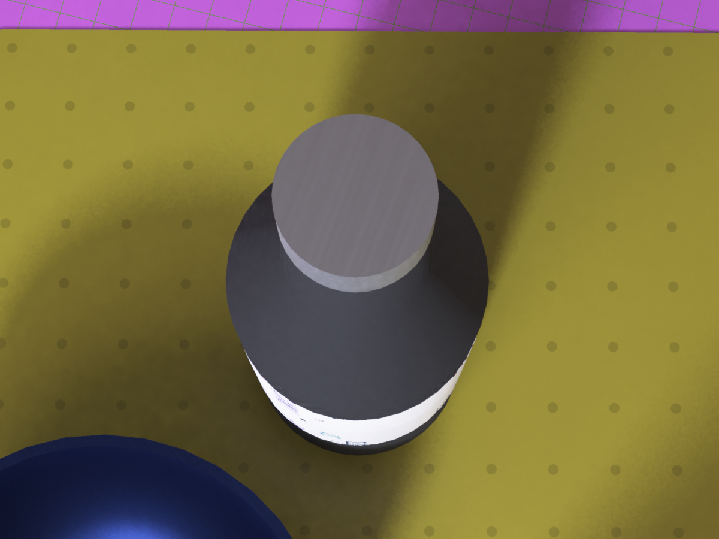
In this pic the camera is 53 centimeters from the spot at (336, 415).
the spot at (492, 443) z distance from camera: 67 centimeters
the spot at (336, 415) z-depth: 53 centimeters
